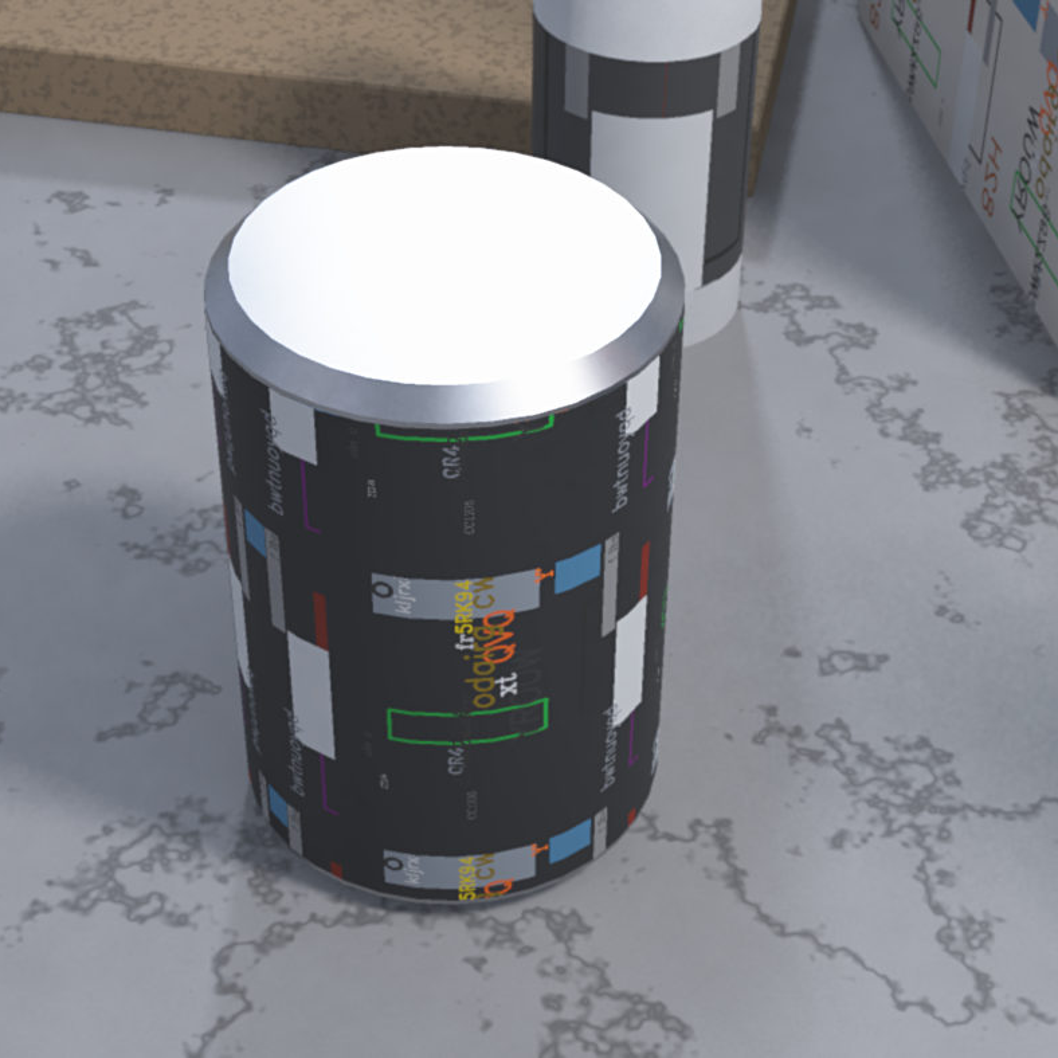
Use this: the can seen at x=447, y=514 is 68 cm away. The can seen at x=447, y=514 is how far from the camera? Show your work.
Distance from the camera = 68.0 cm, as given
Answer: 68.0 cm
